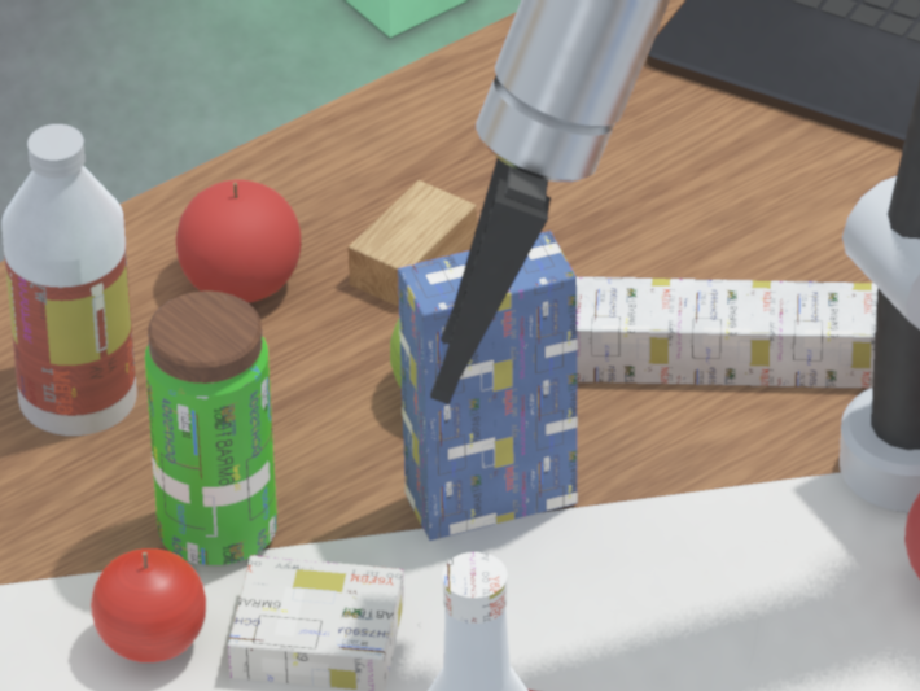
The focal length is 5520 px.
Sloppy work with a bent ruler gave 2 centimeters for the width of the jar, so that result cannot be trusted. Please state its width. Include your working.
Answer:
Depth ≈ 293.5 cm
Opposite edges: (151, 431), (271, 425)
Span in the image = √((271 − 151)² + (431 − 425)²) = 120 px
Real span = depth × span in the image ÷ focal length = 293.5 × 120 ÷ 5520 = 6.4 cm
